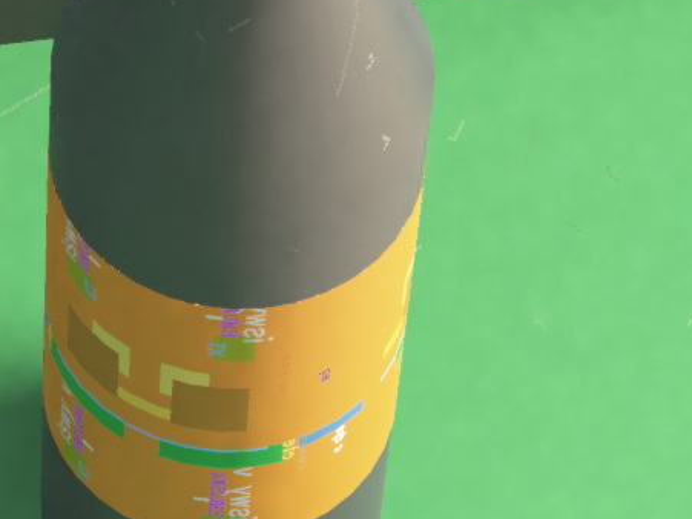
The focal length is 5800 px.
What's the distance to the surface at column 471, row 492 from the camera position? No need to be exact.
102 cm
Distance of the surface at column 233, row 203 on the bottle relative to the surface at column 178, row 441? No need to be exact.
7 cm
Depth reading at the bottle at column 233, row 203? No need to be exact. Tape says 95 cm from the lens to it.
95 cm
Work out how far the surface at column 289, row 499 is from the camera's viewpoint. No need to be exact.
104 cm
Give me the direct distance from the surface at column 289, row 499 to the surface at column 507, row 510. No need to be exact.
8 cm
